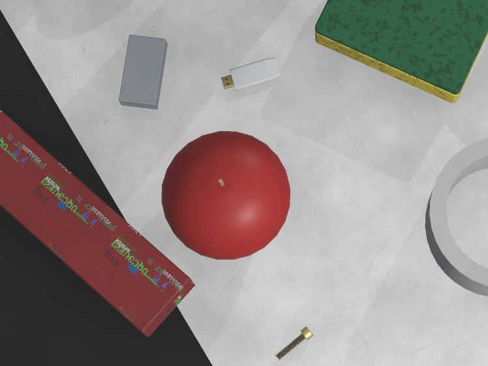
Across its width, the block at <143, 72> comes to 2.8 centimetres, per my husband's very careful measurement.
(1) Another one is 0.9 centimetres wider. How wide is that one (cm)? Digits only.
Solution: 3.7
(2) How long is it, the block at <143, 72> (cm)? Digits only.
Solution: 5.1
